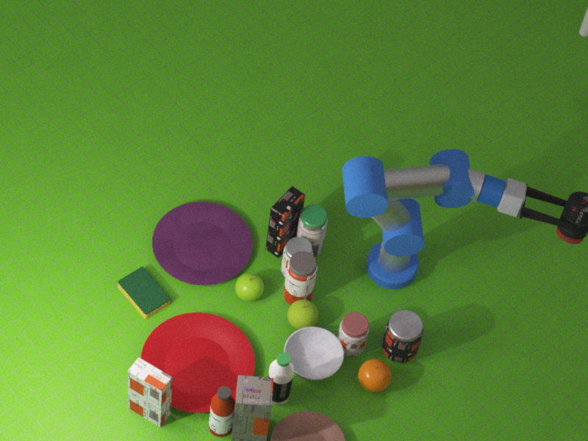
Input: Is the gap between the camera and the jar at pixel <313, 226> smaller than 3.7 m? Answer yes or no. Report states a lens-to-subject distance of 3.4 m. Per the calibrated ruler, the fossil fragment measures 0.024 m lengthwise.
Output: Yes.
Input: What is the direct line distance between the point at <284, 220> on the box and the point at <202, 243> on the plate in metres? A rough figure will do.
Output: 0.2 m.
